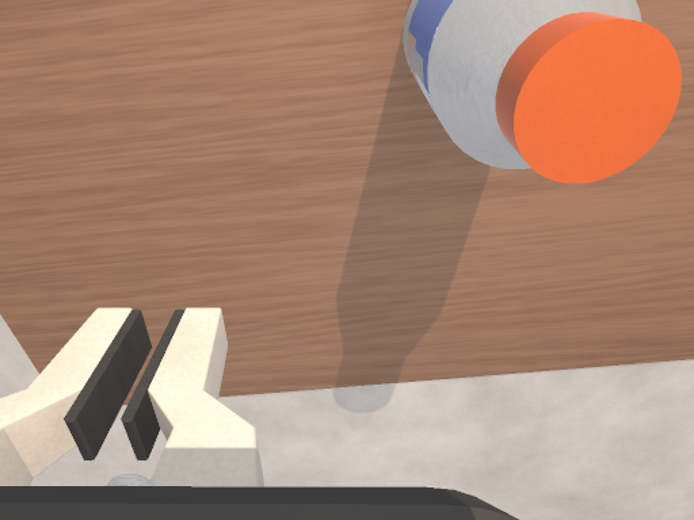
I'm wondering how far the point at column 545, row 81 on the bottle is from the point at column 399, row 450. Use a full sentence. The 3D distance between the point at column 545, row 81 on the bottle and the point at column 399, row 450 comes to 28cm.
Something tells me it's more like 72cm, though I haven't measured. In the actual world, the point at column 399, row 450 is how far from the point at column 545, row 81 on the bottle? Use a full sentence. The direct distance between the point at column 545, row 81 on the bottle and the point at column 399, row 450 works out to 28cm.
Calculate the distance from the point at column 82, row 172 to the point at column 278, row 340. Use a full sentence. Between the point at column 82, row 172 and the point at column 278, row 340, the distance is 12.6cm.
